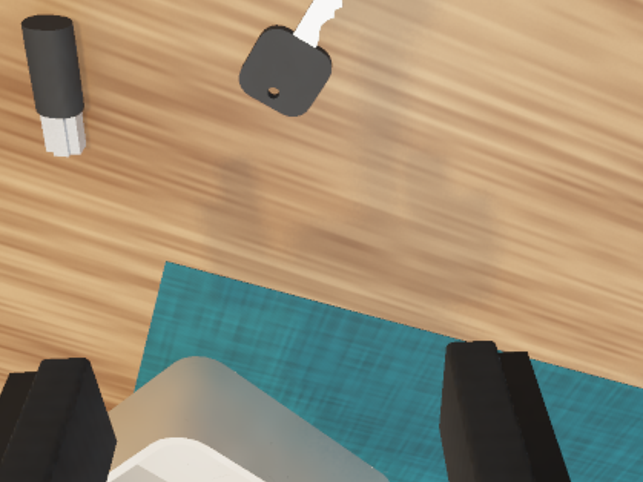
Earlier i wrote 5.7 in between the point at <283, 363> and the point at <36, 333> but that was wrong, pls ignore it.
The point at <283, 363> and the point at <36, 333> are 4.3 in apart.
